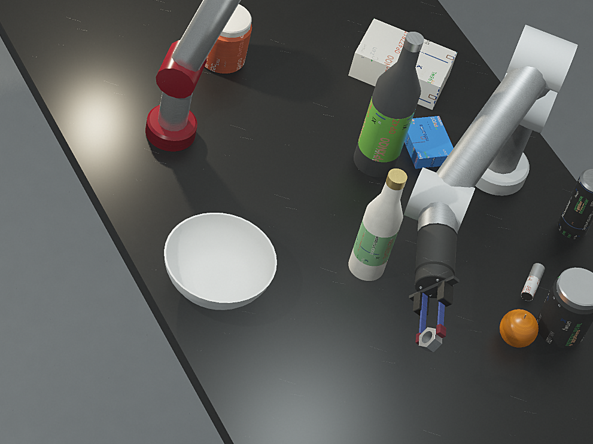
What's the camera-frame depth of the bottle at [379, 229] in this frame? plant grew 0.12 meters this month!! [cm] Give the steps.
Physical span ≈ 5.8 cm
Edge pixels: (363, 218), (398, 230)
Apparent span = sqrt((398 - 363)^2 + (230 - 218)^2) = 37 px
Focal length ≈ 1590 px
Depth = focal length * physical span / apparent span = 1590 * 5.8 / 37 = 249.2 cm
